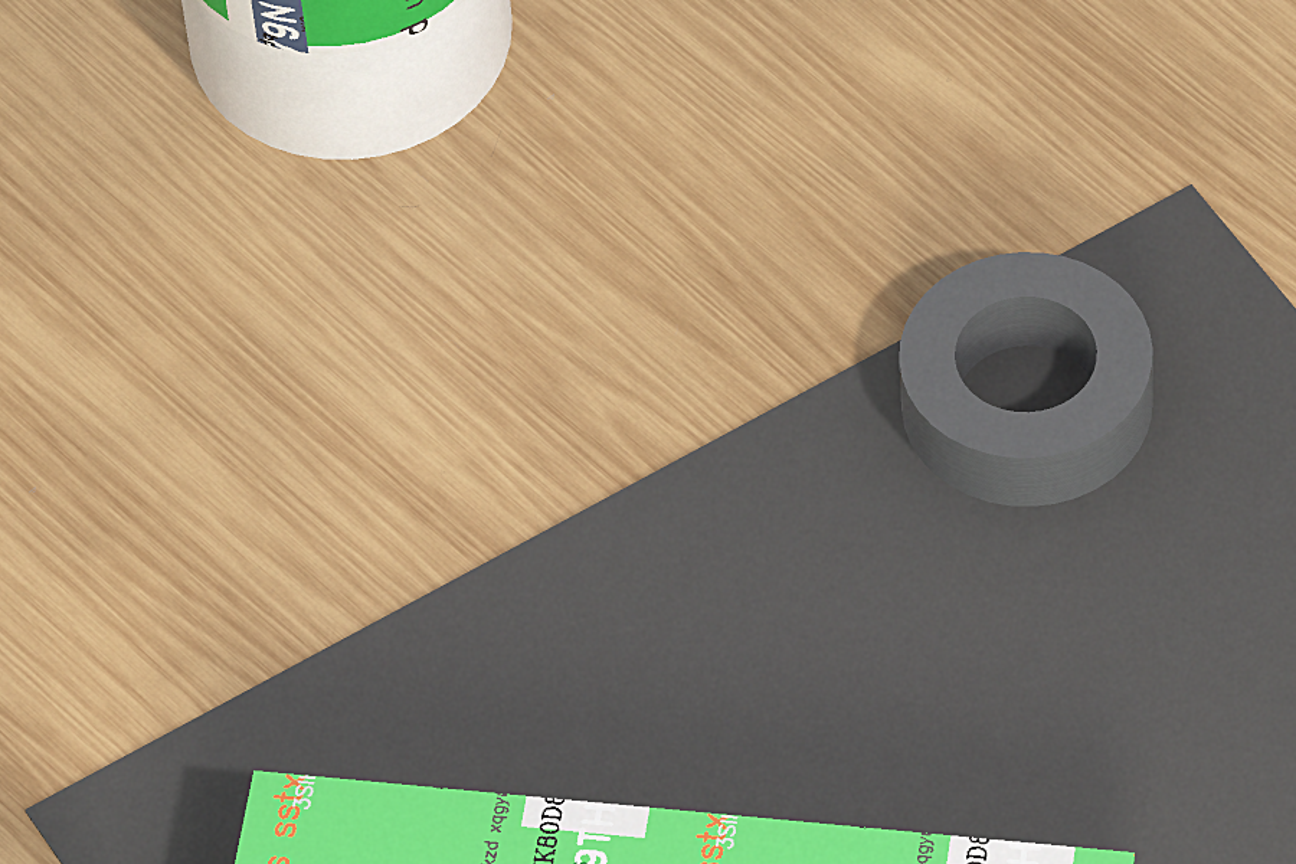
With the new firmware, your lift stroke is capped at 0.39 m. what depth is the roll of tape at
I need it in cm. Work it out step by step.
Actual span ≈ 5.6 cm
Endpoints: (900, 385), (1152, 373)
Apparent span = sqrt((1152 - 900)^2 + (385 - 373)^2) = 252 px
Focal length ≈ 8090 px
Distance = focal length * actual span / apparent span = 8090 * 5.6 / 252 = 179.8 cm
